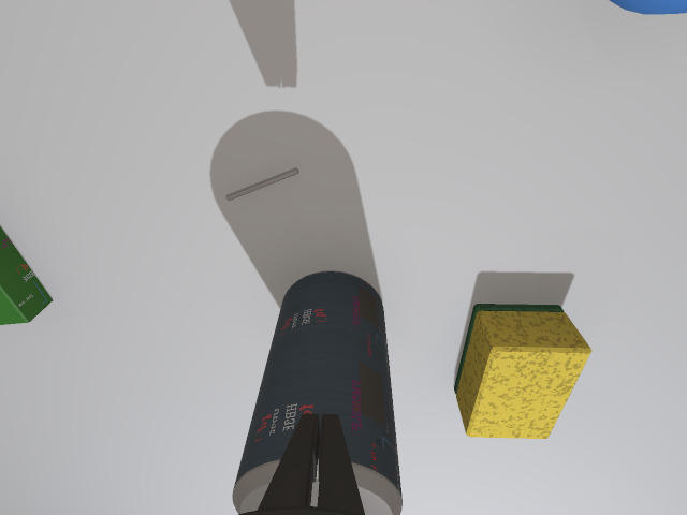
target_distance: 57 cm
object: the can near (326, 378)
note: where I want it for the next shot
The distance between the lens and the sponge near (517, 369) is 21.3 cm.
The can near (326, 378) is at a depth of 15.6 cm.
